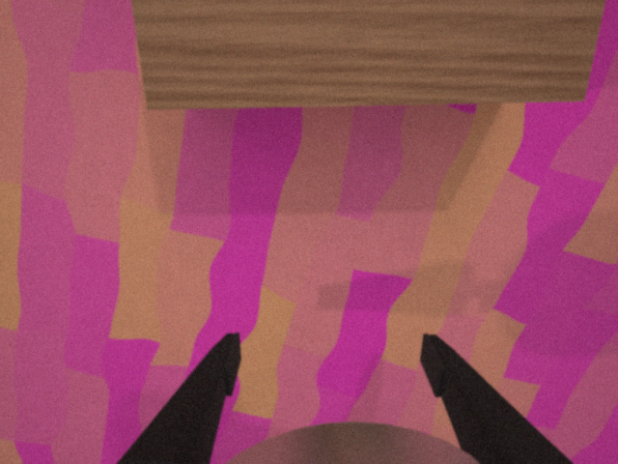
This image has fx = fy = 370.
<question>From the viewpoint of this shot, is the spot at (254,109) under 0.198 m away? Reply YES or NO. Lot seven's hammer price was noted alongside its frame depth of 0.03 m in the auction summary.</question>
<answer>YES.</answer>
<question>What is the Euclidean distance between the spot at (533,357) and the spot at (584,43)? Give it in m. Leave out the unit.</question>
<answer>0.159</answer>
